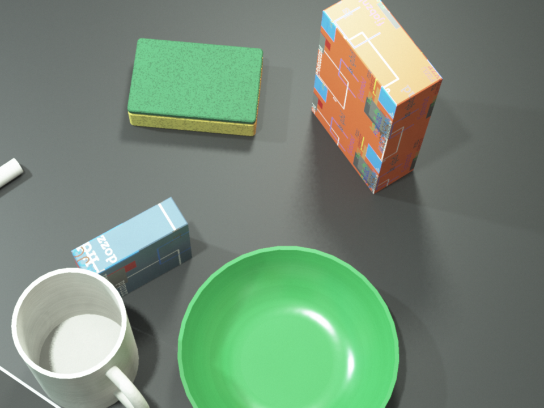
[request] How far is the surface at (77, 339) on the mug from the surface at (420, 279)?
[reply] 28.2 cm
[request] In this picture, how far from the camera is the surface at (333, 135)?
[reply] 103.1 cm
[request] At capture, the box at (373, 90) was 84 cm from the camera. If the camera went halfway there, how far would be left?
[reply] 42 cm
